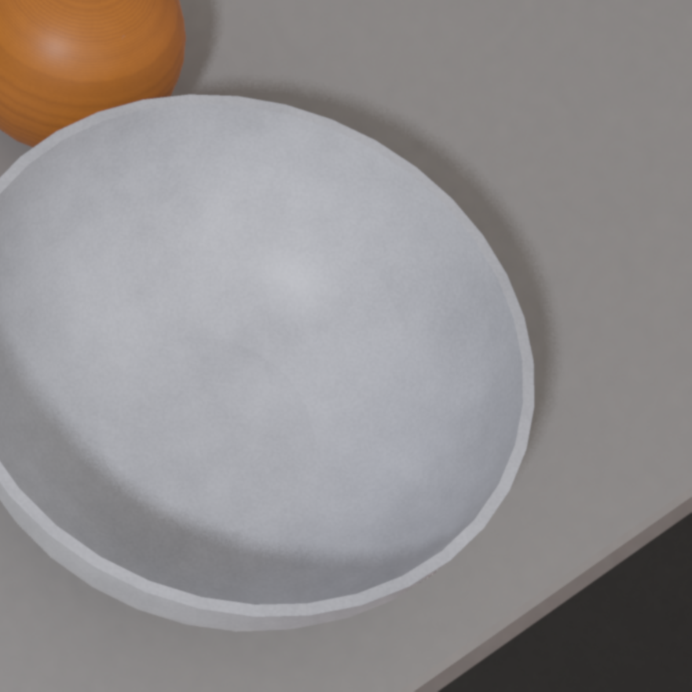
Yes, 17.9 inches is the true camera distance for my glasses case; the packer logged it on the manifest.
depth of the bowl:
23 inches.
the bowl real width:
5.9 inches.
